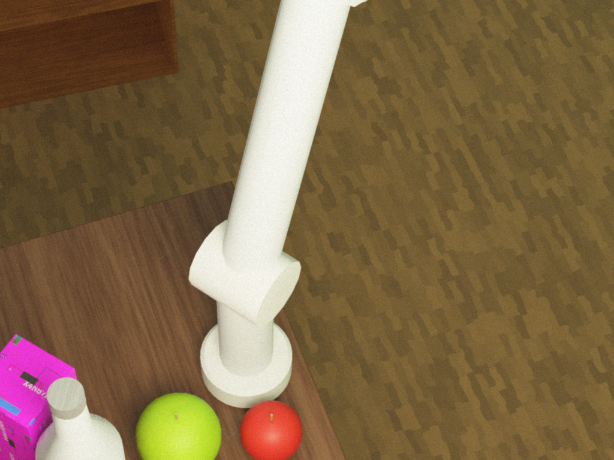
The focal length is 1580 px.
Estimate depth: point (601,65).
2.8 metres
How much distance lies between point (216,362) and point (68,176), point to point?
1.12 metres
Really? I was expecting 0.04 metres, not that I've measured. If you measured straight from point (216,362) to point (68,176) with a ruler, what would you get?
1.12 metres
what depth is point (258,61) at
2.78 metres
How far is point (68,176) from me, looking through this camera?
2.65 metres
